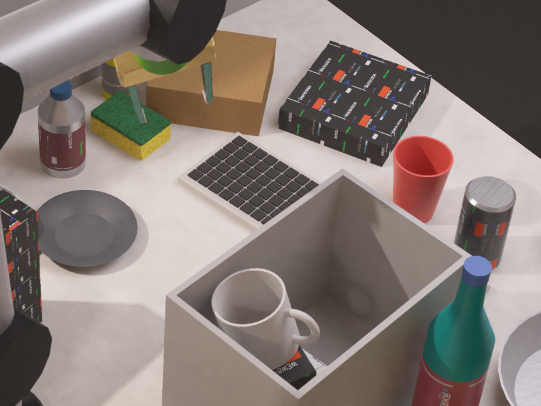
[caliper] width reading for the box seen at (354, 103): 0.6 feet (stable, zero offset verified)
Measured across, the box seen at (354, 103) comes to 0.6 feet.
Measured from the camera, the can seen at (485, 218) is 7.1 feet away.
